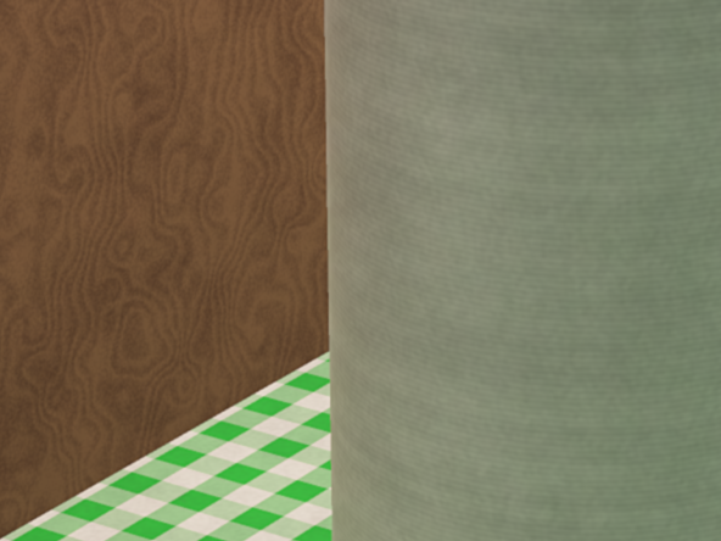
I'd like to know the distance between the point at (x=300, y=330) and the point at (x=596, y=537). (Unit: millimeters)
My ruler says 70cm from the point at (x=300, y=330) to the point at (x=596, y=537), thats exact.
700
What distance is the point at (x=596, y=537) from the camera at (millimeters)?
435
